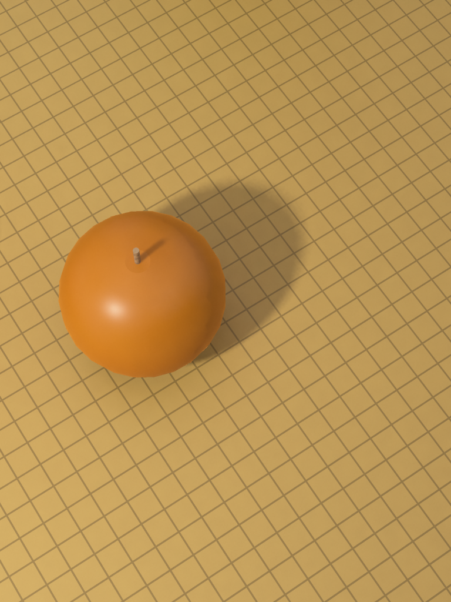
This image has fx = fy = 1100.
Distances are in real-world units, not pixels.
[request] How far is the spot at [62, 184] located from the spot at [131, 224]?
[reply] approximately 8.9cm
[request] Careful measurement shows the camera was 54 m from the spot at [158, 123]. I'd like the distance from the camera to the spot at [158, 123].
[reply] Roughly 53.8cm. The 54 m figure must have the wrong number or unit.
